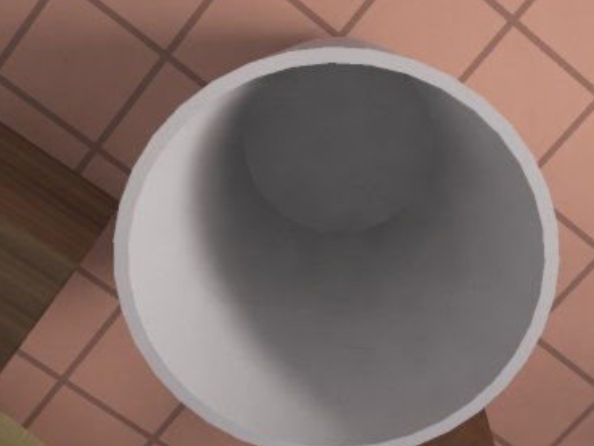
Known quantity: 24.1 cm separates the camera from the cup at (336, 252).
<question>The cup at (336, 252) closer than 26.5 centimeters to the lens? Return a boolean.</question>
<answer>true</answer>
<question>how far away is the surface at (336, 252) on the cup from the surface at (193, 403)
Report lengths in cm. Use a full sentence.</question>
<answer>A straight line from the surface at (336, 252) on the cup to the surface at (193, 403) would be 7.7 centimeters long.</answer>
